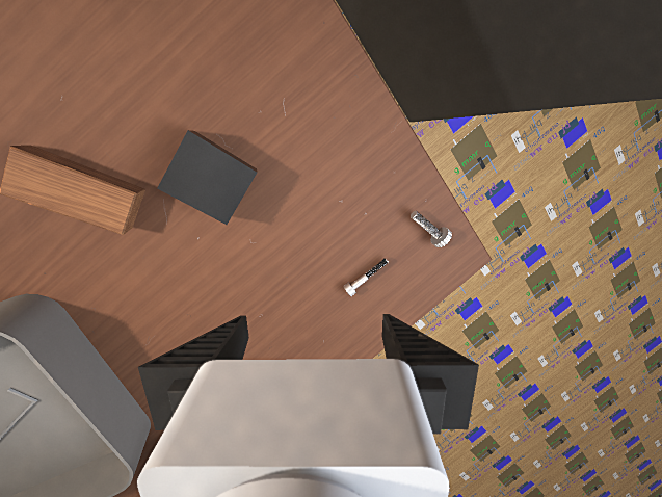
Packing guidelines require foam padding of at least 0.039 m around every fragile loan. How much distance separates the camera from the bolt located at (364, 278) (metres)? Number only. 0.355
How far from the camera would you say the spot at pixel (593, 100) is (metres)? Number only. 0.514
